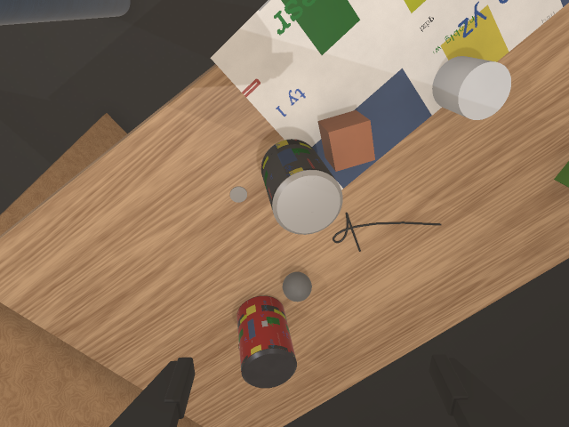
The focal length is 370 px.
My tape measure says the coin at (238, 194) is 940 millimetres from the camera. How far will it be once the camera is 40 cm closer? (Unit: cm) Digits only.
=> 54
